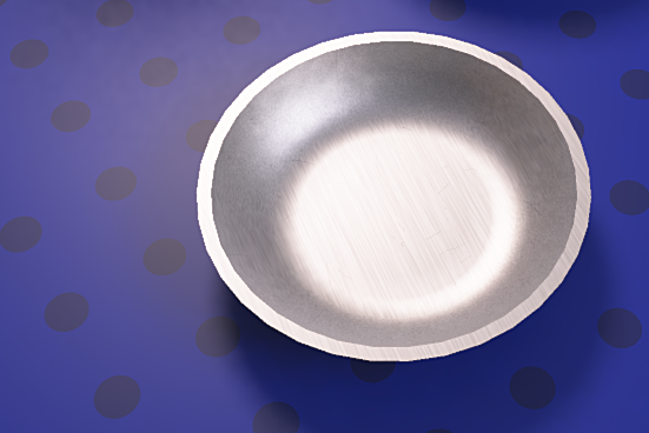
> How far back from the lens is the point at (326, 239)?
10.9 inches
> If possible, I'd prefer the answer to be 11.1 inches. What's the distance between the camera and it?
10.9 inches
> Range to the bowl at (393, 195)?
11.1 inches
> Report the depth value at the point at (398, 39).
11.4 inches
